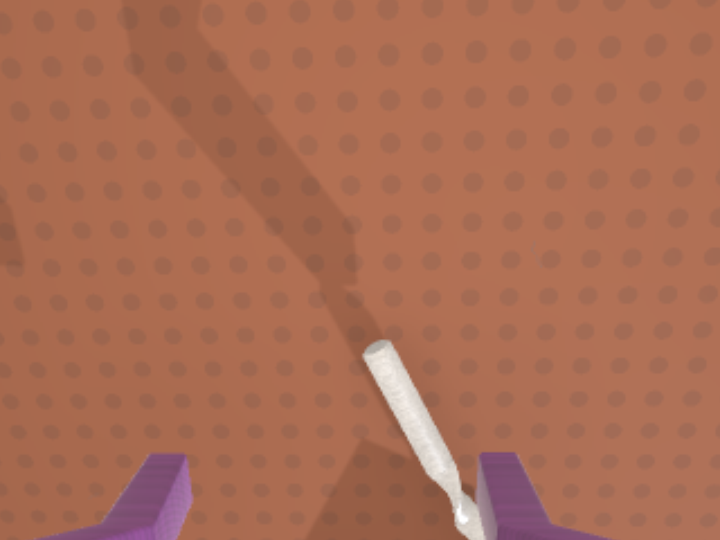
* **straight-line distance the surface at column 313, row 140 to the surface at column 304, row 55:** 0.019 meters
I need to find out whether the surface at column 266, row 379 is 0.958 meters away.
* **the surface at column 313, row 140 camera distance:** 0.134 meters
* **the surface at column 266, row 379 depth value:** 0.154 meters
